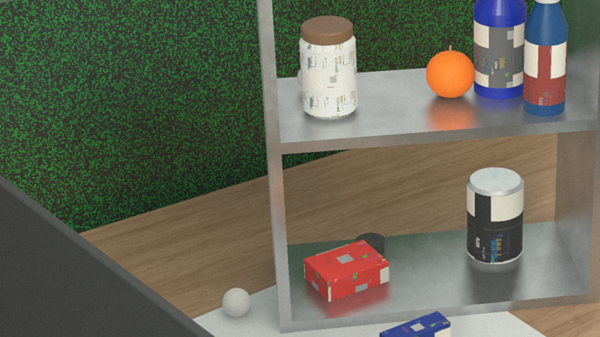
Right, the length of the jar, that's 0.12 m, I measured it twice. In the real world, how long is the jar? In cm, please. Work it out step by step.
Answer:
Actual span = 12.0 cm (as stated)
Answer: 12.0 cm
